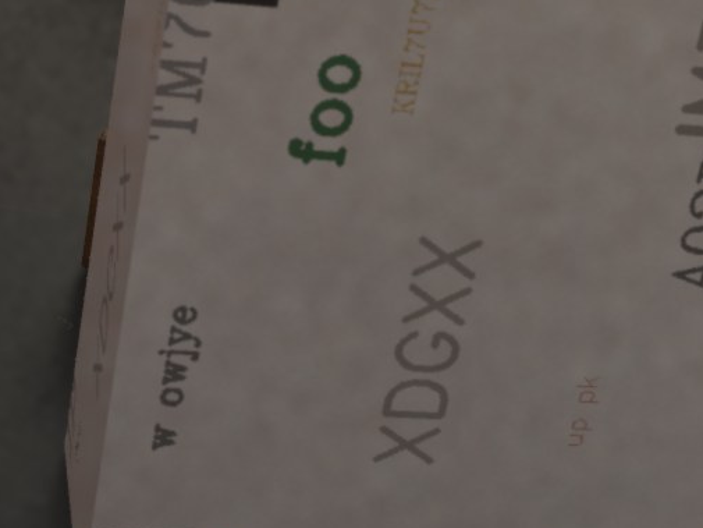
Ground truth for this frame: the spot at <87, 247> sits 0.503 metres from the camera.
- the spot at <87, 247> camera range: 0.503 metres
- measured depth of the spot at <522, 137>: 0.376 metres
